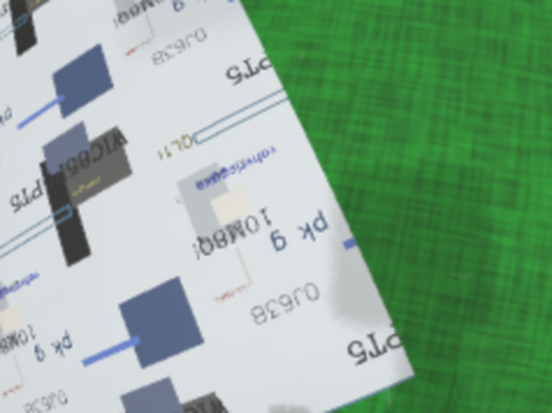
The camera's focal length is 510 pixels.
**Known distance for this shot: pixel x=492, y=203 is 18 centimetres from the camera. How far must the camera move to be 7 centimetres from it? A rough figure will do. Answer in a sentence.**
It works out to 11 centimetres.

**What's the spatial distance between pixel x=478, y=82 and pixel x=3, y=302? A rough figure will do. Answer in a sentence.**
The direct distance between pixel x=478, y=82 and pixel x=3, y=302 works out to 24 centimetres.

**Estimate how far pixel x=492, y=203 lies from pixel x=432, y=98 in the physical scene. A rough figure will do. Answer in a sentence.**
As the crow flies, pixel x=432, y=98 to pixel x=492, y=203 is 5 centimetres.

